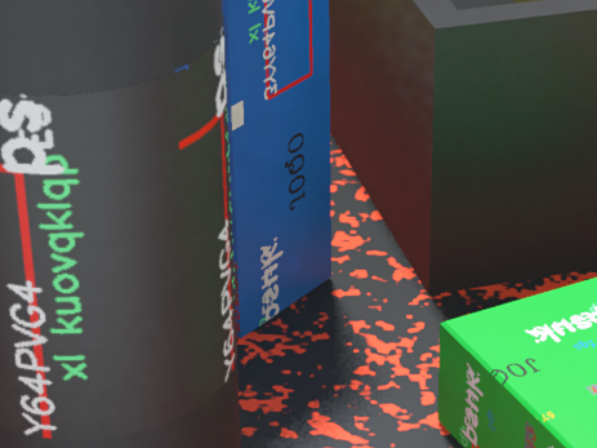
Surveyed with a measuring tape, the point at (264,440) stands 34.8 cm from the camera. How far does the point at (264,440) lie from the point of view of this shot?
34.8 cm.
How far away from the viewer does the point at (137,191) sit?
Approx. 27.9 cm.
